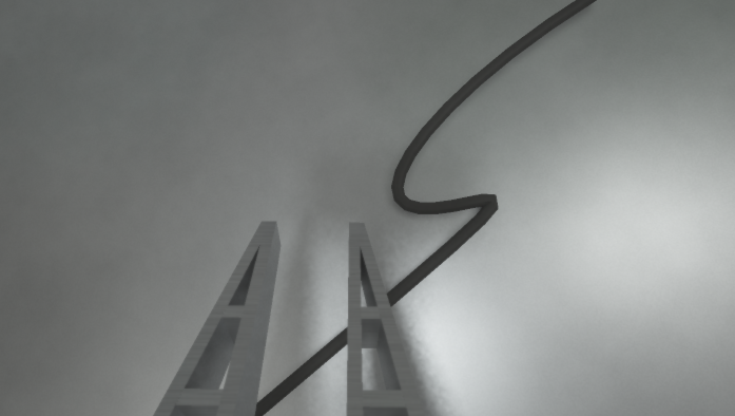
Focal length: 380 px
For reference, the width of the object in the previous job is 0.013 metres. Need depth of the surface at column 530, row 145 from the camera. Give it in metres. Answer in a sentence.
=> The depth of the surface at column 530, row 145 is 0.172 metres.
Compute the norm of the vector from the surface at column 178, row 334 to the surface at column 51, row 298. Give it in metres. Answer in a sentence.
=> Going straight from the surface at column 178, row 334 to the surface at column 51, row 298 covers 0.068 metres.
